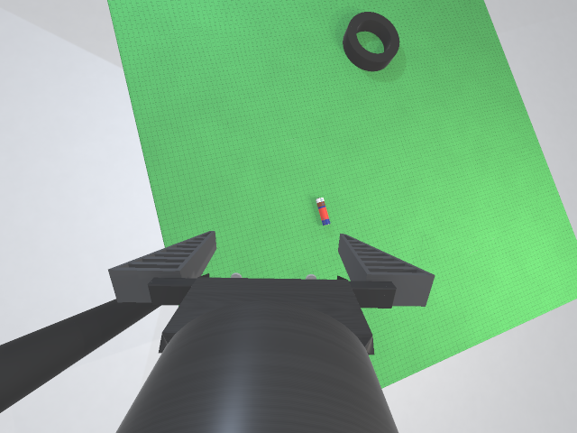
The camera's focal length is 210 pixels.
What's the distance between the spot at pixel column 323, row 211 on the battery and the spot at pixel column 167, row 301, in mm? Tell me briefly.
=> Approximately 311 millimetres.
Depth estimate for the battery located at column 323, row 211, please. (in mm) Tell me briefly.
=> About 383 millimetres.
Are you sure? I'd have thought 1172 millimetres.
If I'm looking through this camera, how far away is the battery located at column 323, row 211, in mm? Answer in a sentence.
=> The depth is 383 millimetres.
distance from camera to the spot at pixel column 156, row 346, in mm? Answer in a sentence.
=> It's roughly 1005 millimetres from the lens.
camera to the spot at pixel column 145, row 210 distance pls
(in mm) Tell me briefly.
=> 1071 millimetres.
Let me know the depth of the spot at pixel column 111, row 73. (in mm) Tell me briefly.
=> 1127 millimetres, roughly.
